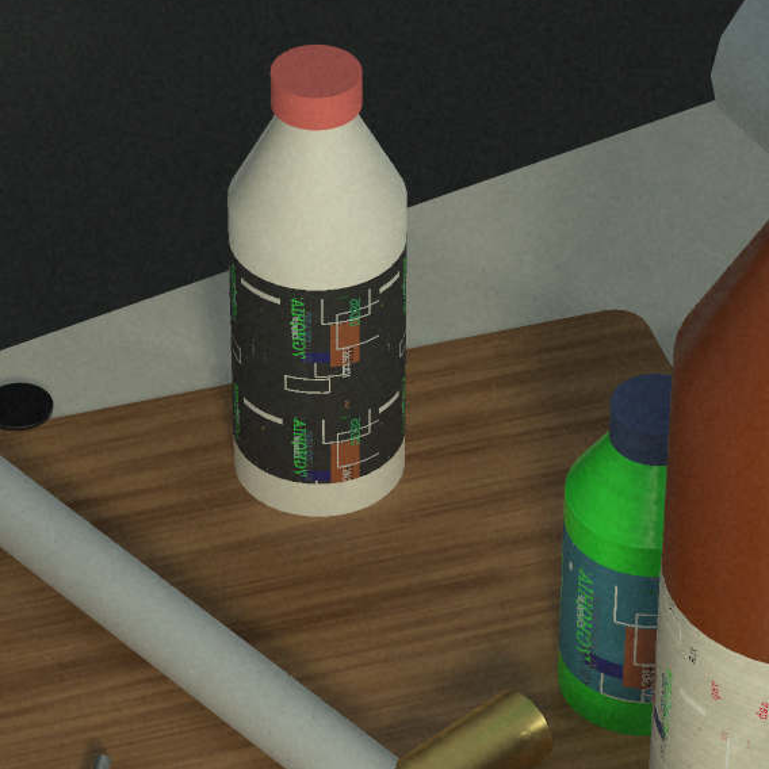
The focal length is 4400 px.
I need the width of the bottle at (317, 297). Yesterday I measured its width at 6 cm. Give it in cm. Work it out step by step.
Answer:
Actual size ≈ 6.0 cm, as given
There's nothing to calculate: the width is 6.0 cm.
